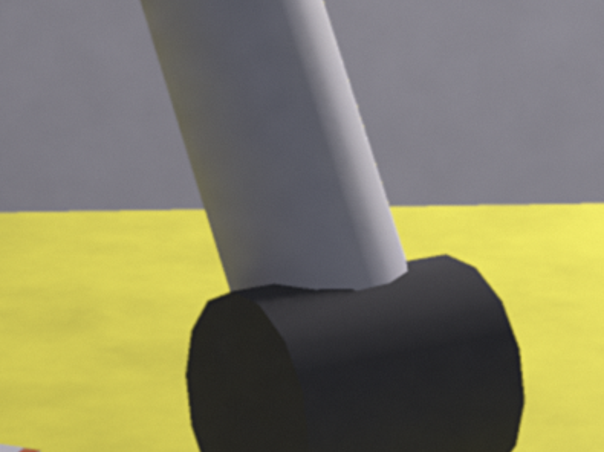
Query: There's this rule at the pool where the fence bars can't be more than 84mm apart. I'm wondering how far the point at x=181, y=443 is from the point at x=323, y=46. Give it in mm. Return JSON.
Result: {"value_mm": 397}
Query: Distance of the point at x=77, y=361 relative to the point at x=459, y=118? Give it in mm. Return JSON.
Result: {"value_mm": 2220}
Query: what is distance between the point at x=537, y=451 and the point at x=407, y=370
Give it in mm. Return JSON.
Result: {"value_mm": 414}
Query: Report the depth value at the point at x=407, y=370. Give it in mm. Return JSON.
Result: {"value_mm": 703}
